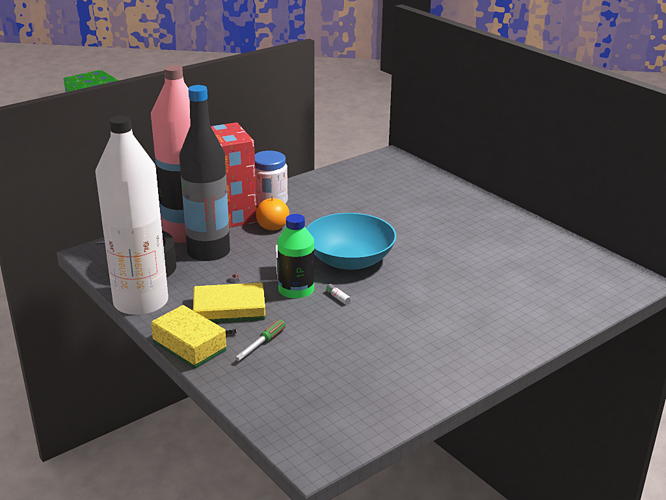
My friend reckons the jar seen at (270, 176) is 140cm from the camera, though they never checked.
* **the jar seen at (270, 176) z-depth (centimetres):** 169
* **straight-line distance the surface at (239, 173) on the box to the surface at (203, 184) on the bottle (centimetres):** 14
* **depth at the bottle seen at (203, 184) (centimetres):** 149
